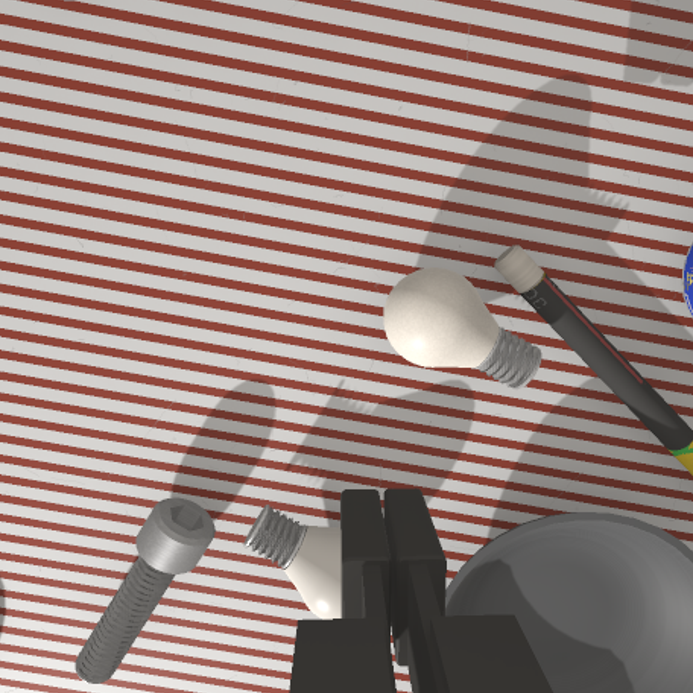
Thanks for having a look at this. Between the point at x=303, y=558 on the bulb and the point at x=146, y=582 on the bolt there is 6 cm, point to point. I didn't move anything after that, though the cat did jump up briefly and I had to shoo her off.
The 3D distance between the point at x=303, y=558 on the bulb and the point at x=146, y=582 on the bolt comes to 6 cm.
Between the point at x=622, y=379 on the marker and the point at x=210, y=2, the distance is 20 cm.
